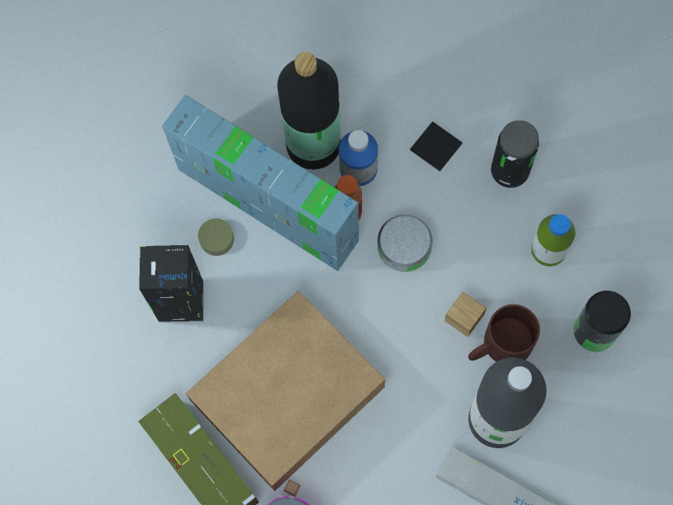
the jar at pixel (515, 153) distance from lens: 2 m.
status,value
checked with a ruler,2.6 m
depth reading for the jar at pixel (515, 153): 2.6 m.
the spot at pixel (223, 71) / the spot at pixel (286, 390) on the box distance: 0.7 m.
